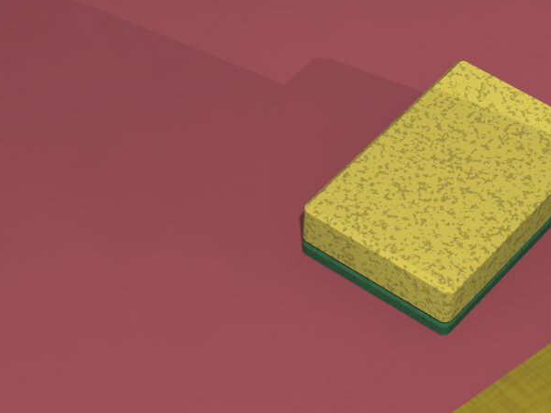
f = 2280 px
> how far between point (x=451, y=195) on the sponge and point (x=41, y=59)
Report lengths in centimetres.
18.4 cm
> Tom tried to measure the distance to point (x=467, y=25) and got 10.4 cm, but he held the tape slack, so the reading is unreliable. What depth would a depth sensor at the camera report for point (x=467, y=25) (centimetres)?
The camera is 92.7 cm from point (x=467, y=25).
